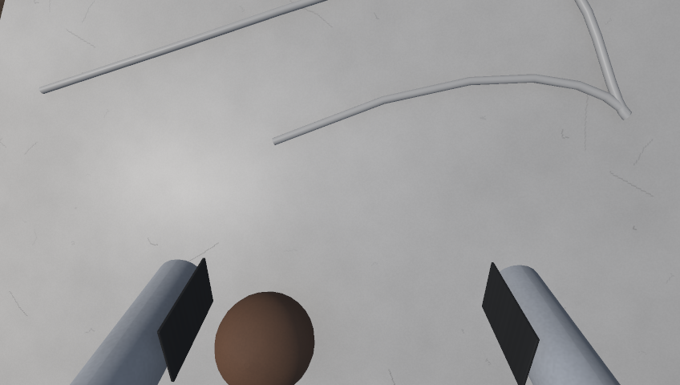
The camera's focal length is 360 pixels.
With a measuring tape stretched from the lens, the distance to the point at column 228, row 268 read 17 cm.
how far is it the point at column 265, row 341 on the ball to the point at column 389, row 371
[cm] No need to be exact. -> It comes to 6 cm.
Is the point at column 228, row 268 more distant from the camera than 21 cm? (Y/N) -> N.
